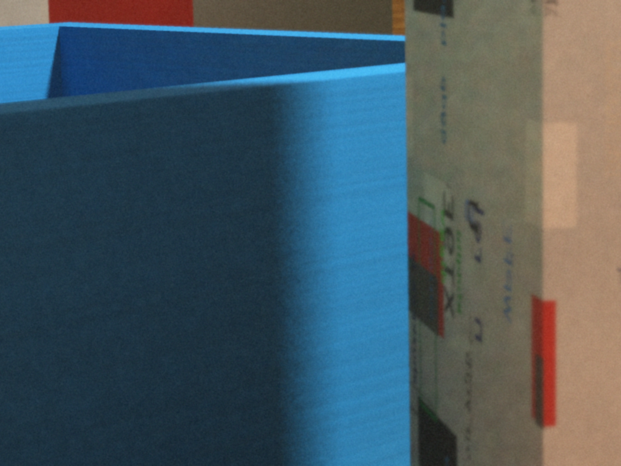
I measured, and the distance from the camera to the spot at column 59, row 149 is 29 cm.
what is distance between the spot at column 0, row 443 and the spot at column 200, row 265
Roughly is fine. 5 cm
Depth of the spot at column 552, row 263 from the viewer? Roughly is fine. 23 cm
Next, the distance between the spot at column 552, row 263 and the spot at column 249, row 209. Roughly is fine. 10 cm
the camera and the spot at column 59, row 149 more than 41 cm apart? no
